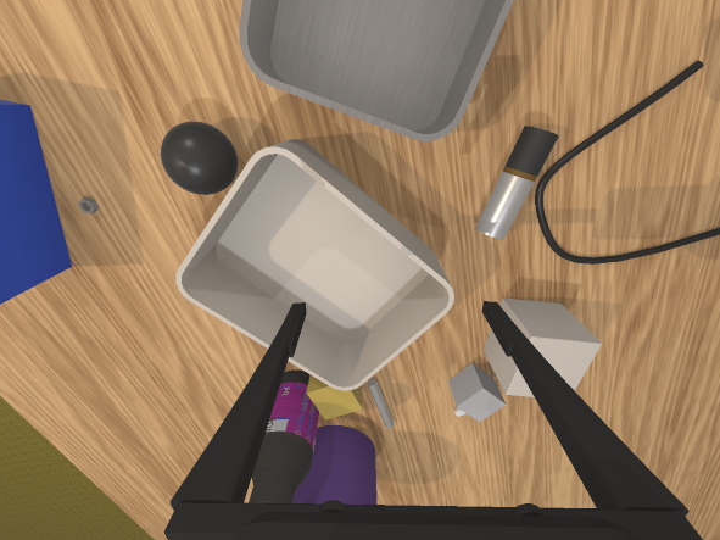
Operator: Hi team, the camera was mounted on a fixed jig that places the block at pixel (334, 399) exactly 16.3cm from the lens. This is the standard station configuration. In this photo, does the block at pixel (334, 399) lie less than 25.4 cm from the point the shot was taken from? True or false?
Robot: true
